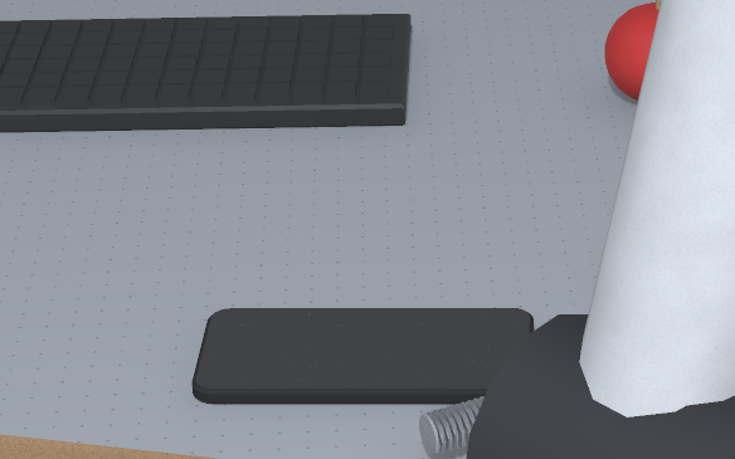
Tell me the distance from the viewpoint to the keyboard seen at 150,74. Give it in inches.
56.6
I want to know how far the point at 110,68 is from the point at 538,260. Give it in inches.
12.6
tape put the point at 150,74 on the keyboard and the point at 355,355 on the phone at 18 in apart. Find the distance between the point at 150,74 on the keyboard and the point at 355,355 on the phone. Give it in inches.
18
